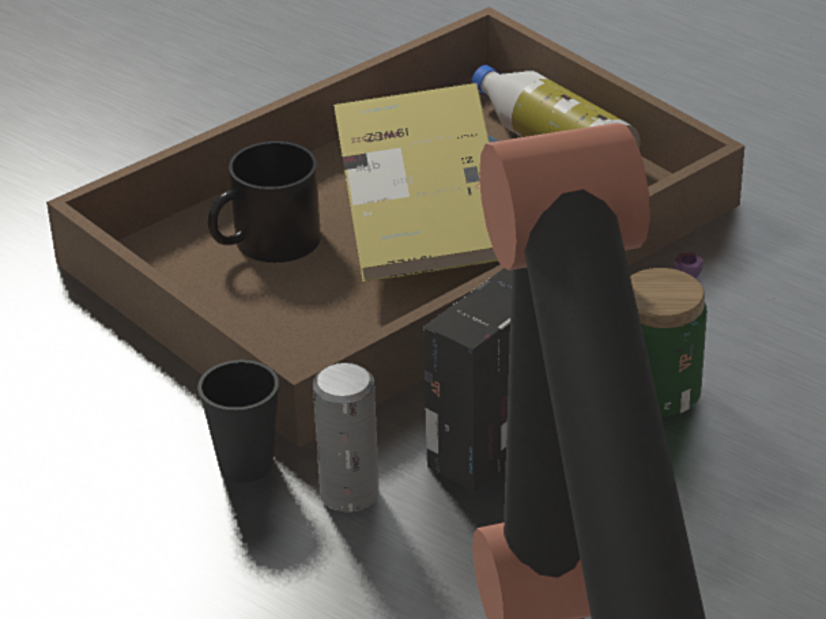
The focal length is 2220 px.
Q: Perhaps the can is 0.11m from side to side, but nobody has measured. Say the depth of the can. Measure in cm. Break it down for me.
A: Physical span: about 5.1 cm
Edges: (318, 439), (376, 436)
Span in pixels = sqrt((376 - 318)^2 + (439 - 436)^2) = 58 px
Depth = focal length * physical span / span in pixels = 2220 * 5.1 / 58 = 195.2 cm
